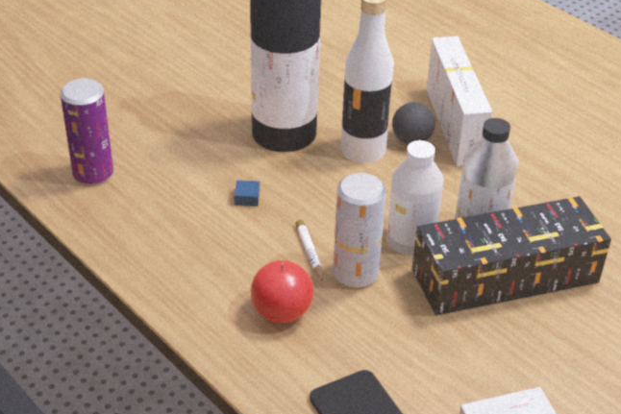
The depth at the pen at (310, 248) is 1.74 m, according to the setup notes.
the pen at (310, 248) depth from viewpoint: 1.74 m
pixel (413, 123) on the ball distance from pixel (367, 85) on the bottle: 0.14 m
